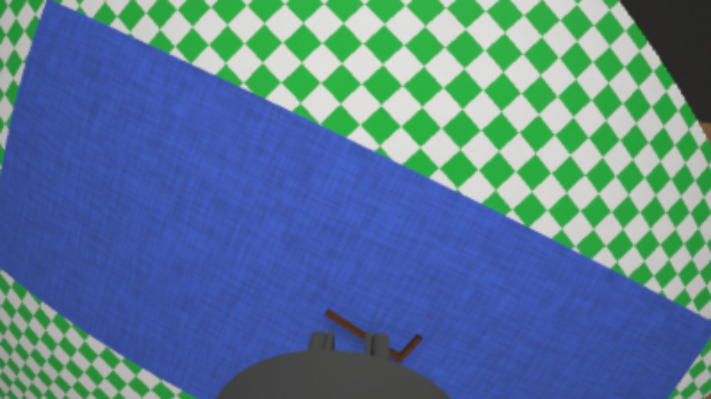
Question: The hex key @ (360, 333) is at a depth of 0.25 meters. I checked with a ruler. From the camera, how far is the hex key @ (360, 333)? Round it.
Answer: 0.25 meters

